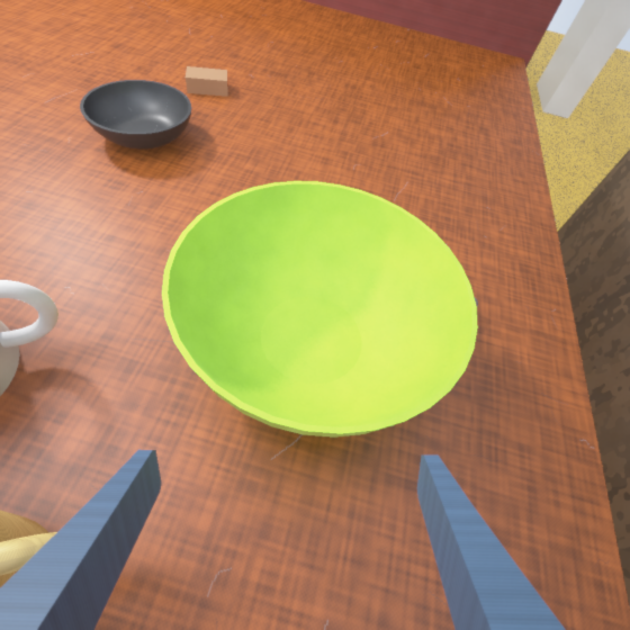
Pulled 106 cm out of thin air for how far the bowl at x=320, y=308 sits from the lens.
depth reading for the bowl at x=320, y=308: 31 cm.
